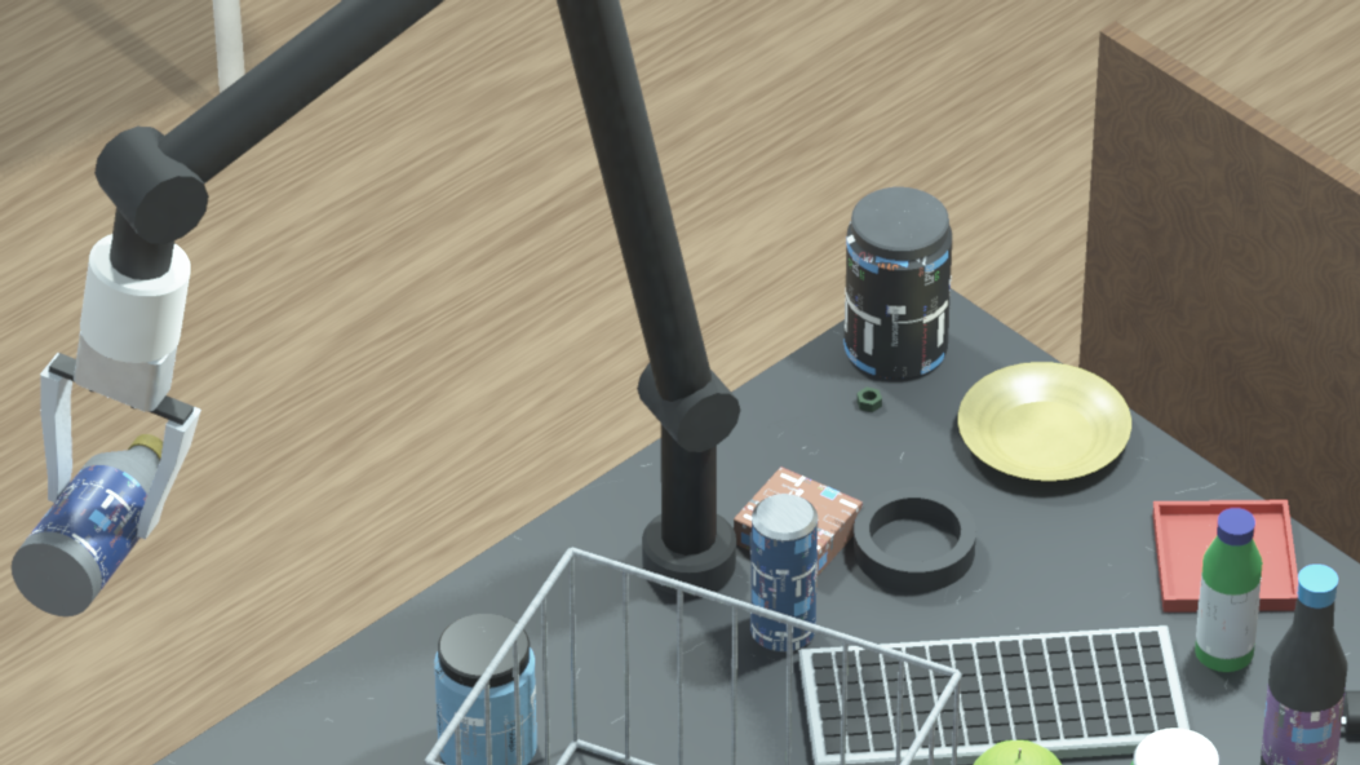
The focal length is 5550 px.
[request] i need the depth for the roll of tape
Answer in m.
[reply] Maybe 4.53 metres.
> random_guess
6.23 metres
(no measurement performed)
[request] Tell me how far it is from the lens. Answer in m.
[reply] The depth is 4.53 metres.
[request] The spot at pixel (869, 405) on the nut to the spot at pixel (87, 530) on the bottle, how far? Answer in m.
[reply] About 0.85 metres.
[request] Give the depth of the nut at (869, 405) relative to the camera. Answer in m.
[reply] Roughly 4.7 metres.
